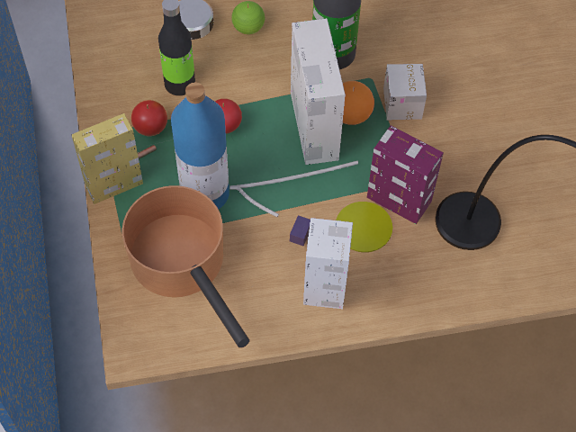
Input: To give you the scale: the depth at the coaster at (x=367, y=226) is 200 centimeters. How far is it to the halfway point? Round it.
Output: 100 centimeters.
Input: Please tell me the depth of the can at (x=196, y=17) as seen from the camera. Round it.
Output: 219 centimeters.
